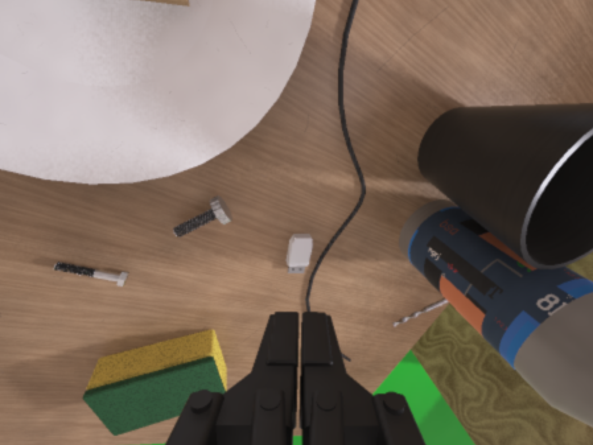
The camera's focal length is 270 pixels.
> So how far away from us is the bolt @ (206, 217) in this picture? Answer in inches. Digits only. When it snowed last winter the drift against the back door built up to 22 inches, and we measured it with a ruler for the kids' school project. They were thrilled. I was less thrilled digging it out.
7
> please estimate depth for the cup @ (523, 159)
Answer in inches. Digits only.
5
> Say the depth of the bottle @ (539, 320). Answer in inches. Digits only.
5
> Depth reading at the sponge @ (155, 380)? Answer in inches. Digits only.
8
